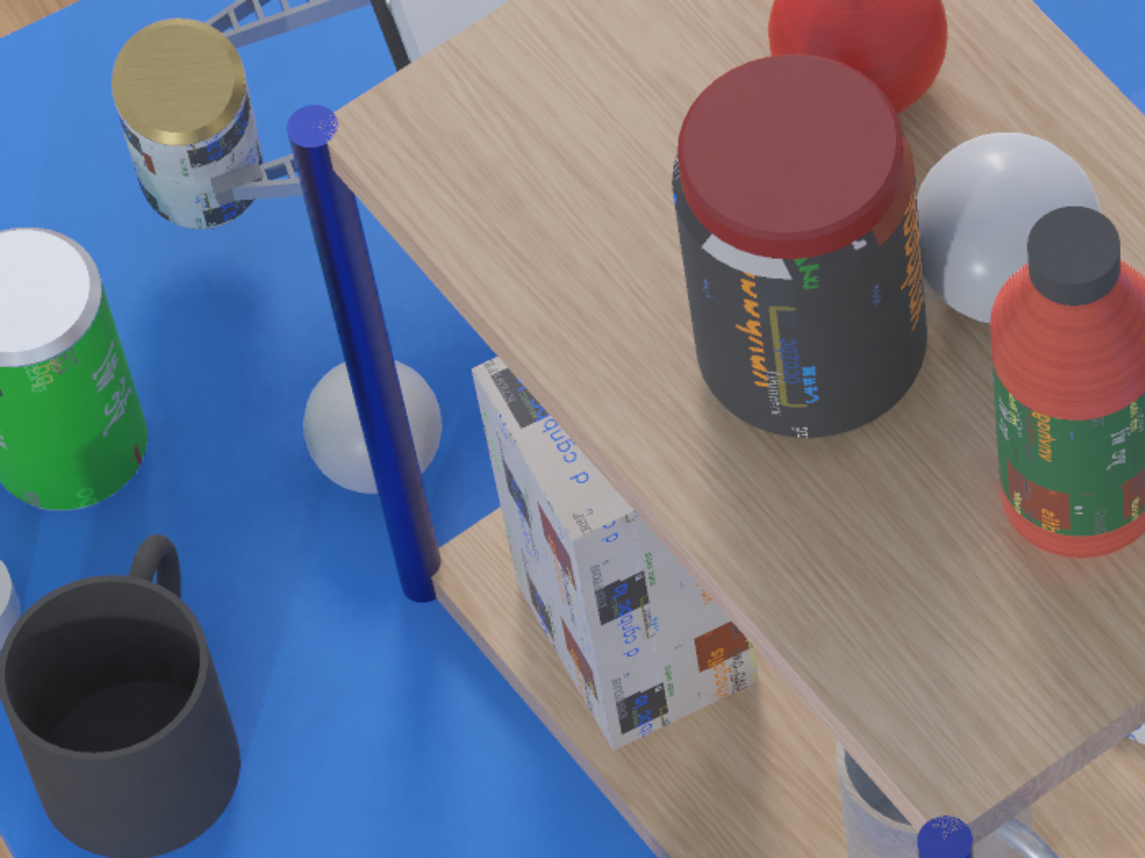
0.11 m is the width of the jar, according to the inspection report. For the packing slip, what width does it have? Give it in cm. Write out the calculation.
Physical size ~ 11.0 cm (from the question)
There's nothing to calculate: the width is 11.0 cm.
